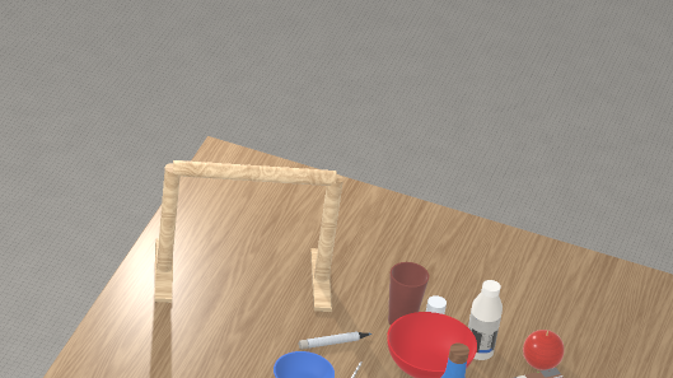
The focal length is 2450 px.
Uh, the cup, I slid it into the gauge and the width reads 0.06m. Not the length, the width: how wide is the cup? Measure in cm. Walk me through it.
Physical span ≈ 6.0 cm (as stated)
So the width is 6.0 cm.
